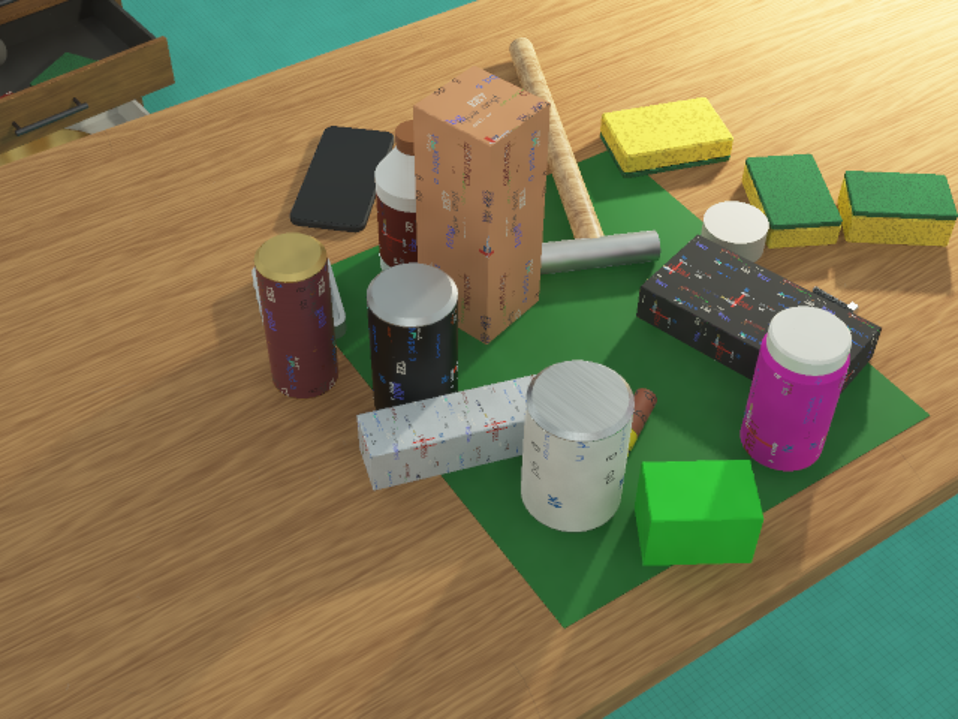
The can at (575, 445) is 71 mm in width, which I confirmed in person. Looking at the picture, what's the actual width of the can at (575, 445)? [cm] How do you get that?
Real span ≈ 7.1 cm (given)
No estimate is needed, so the answer is 7.1 cm.
